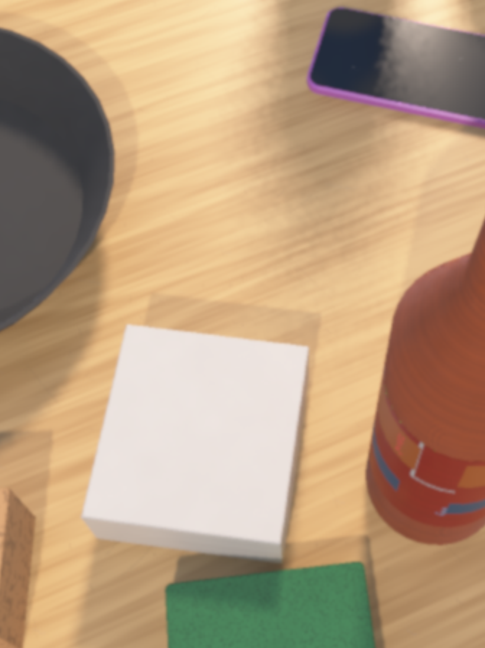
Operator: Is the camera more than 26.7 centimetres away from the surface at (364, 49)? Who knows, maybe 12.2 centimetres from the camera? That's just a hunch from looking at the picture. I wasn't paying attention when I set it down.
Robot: yes
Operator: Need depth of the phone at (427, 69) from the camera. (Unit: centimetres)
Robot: 68
